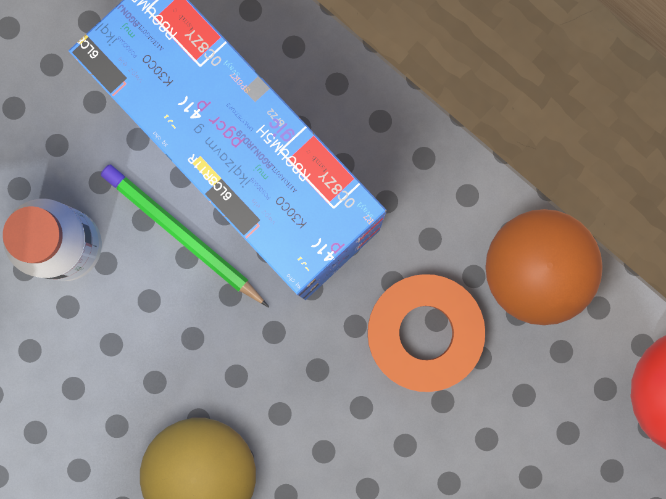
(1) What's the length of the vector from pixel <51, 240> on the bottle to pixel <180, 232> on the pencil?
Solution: Estimated: 0.132 m.
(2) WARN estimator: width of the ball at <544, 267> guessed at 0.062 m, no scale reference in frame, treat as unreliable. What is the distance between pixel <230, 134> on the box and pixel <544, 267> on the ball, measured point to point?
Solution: Approximately 0.225 m.
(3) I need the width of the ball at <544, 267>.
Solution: Around 0.066 m, I'd say.
